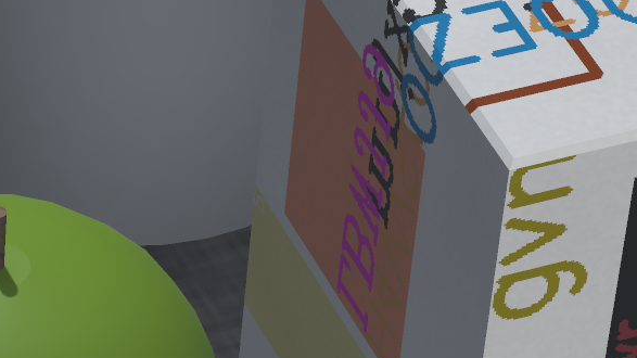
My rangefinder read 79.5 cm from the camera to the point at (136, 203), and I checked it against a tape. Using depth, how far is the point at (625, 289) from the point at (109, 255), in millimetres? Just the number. 191
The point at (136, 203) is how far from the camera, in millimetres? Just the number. 795
